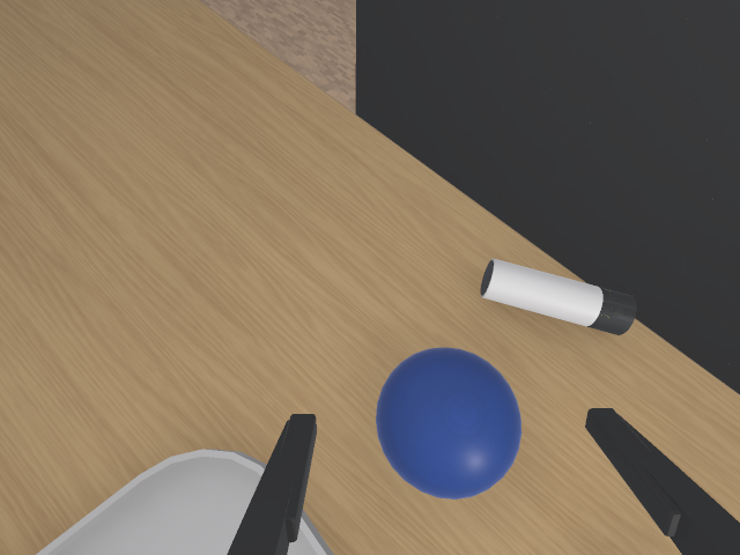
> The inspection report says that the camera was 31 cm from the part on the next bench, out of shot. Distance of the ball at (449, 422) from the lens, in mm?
134
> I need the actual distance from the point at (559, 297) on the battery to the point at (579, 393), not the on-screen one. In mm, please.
48
